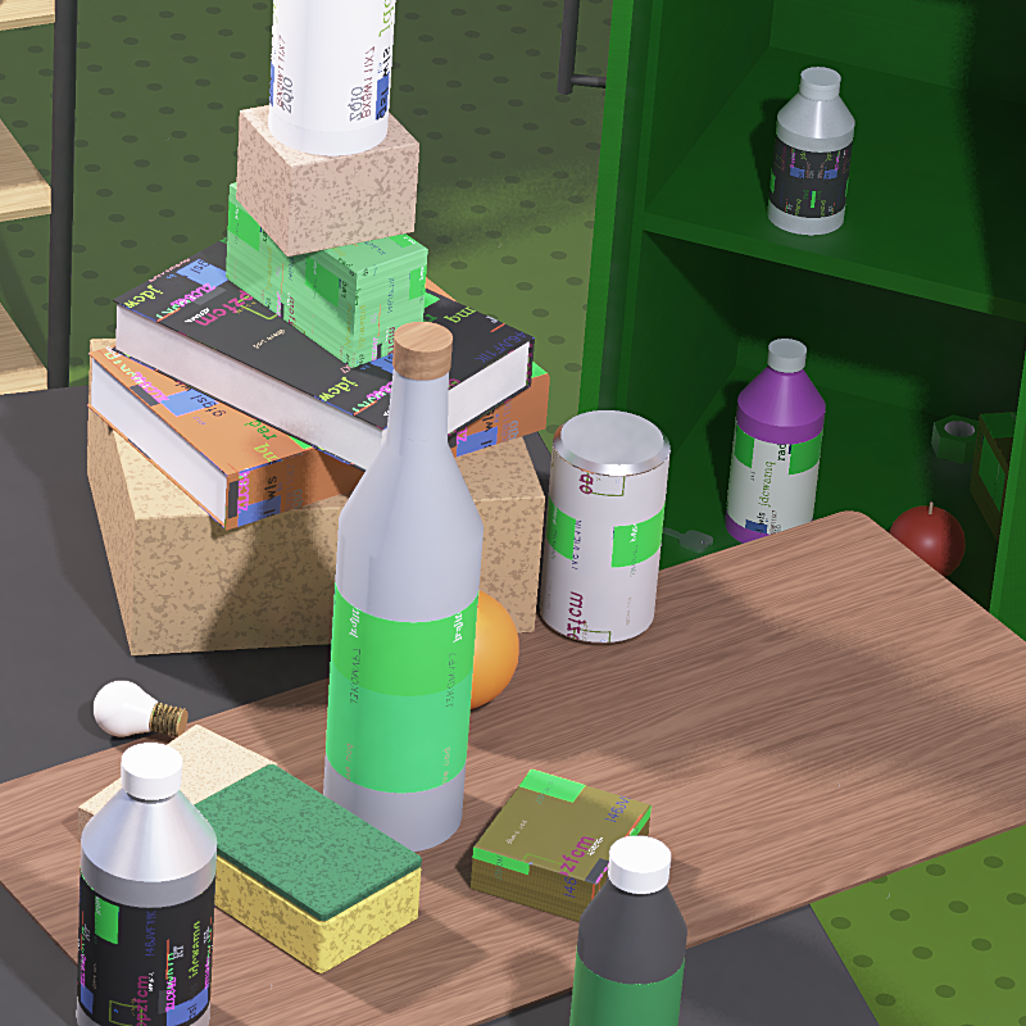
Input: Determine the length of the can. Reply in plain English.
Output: About 0.13 m, I think.
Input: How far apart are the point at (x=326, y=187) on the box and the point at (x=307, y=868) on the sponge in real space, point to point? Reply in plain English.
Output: They're about 0.39 m apart.
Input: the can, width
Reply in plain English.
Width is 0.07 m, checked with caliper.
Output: It's 0.07 m.
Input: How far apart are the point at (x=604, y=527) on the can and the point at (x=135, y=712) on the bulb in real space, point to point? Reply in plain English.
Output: 0.31 m
